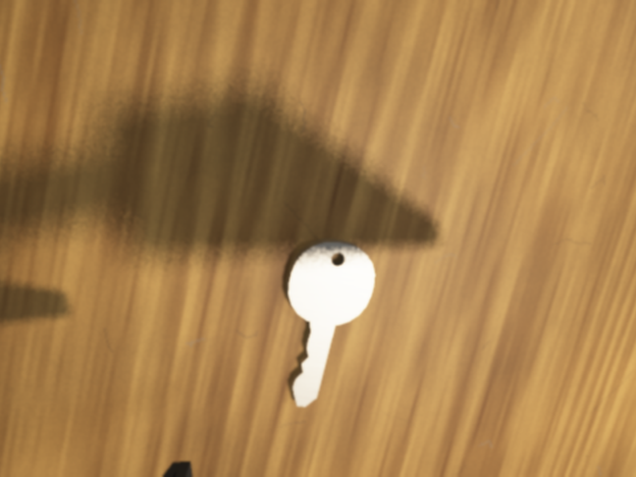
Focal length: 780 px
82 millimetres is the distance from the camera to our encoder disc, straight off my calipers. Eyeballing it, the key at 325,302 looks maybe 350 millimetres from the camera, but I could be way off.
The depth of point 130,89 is 187 millimetres.
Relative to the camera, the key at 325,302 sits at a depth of 210 millimetres.
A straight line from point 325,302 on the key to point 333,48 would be 67 millimetres long.
